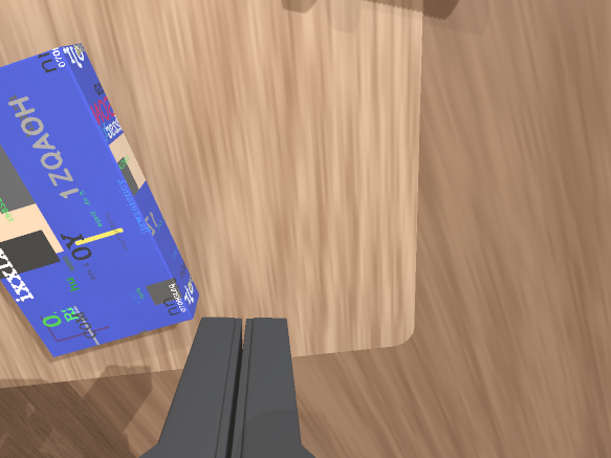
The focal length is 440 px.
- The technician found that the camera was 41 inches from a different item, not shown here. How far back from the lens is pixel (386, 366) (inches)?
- 9.7 inches.
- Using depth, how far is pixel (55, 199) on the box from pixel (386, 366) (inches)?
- 7.3 inches.
